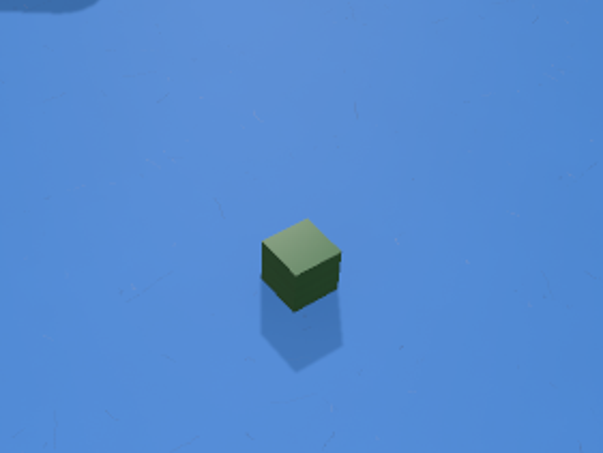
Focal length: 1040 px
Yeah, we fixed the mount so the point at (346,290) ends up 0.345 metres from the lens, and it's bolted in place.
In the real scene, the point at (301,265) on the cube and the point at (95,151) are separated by 0.104 metres, point to point.
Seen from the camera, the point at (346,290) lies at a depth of 0.345 metres.
